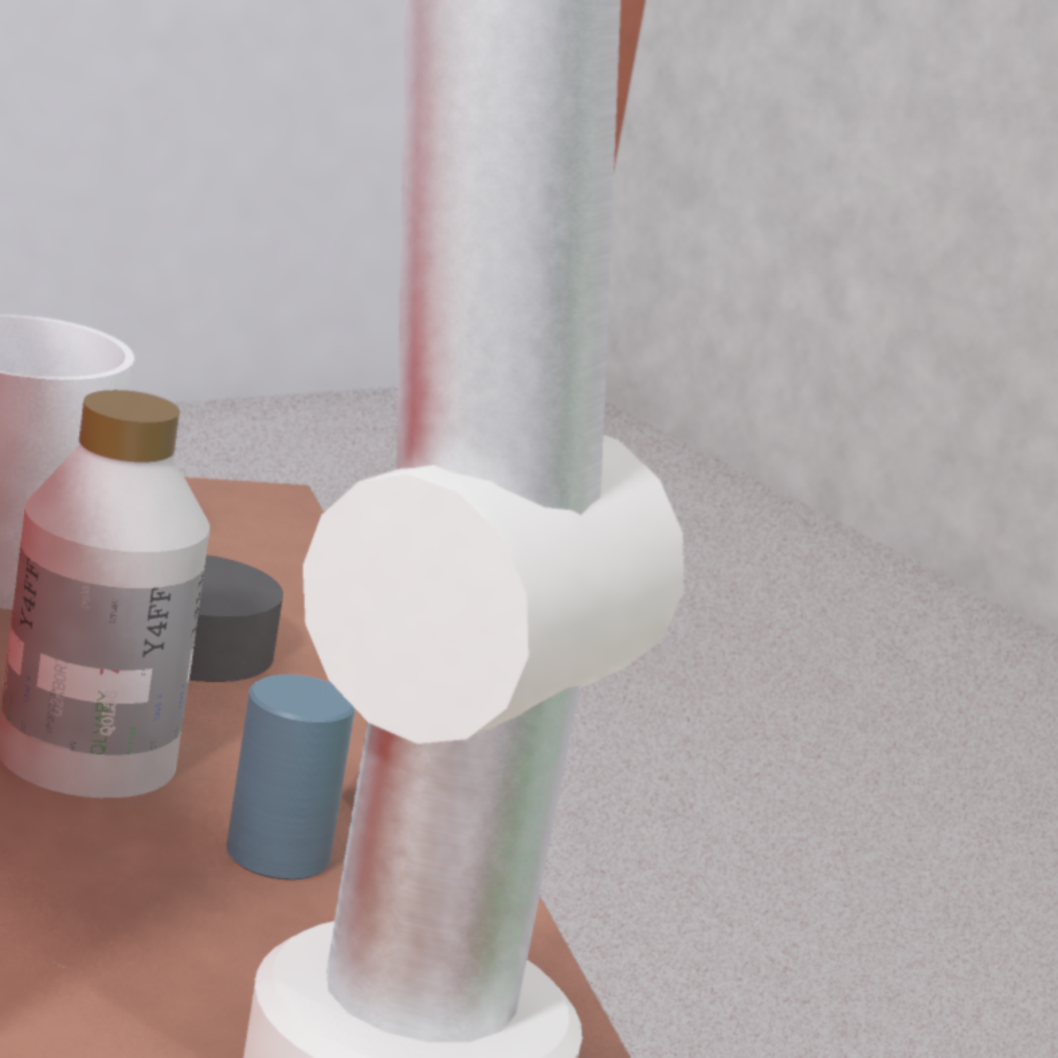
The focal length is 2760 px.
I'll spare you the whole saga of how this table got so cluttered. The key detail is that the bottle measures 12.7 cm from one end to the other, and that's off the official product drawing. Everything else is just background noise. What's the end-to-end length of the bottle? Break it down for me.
Actual span ~ 12.7 cm (from the question)
No estimate is needed, so the answer is 12.7 cm.
